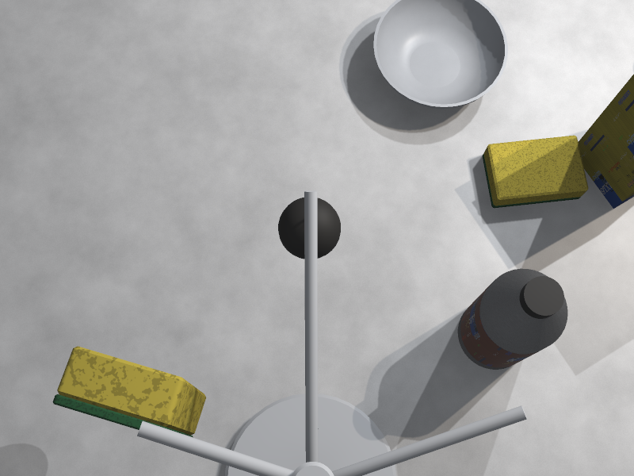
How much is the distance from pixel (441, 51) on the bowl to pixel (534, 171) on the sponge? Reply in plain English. The distance is about 6.5 in.
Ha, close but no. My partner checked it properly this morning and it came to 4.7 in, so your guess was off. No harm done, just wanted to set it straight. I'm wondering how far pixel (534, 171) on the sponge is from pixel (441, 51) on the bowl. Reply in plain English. It comes to 4.7 in.
